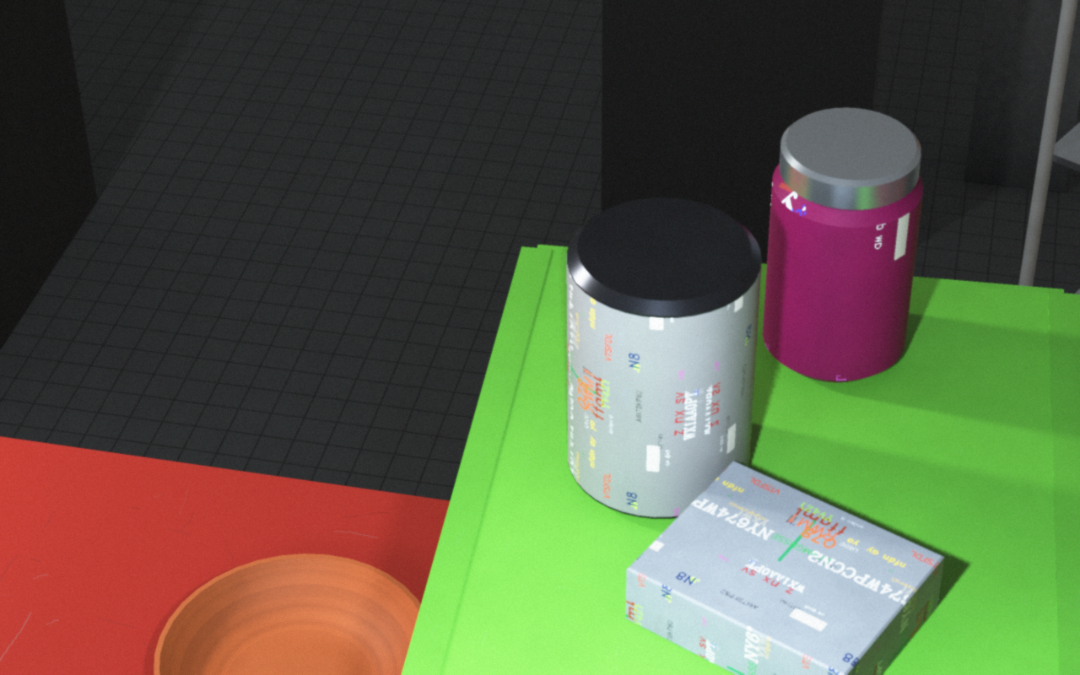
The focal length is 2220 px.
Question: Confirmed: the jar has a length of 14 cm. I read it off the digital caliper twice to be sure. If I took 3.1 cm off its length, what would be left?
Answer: 10.9 cm.

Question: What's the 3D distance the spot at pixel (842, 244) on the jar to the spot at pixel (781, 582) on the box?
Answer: 18.7 cm.

